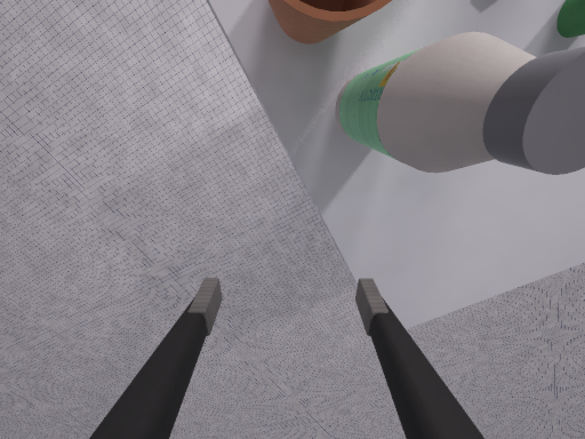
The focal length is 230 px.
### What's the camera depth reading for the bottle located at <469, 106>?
roughly 7.5 cm

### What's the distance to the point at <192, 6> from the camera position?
roughly 74.5 cm

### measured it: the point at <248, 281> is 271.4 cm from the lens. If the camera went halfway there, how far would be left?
135.7 cm

